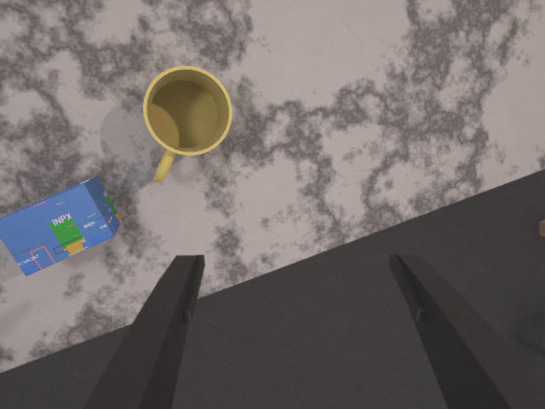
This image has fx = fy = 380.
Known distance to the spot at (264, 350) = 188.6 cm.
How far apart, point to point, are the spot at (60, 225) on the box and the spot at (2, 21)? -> 24.6 cm
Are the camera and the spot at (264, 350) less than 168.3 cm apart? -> no
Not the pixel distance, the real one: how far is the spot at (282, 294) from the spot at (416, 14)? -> 148.9 cm
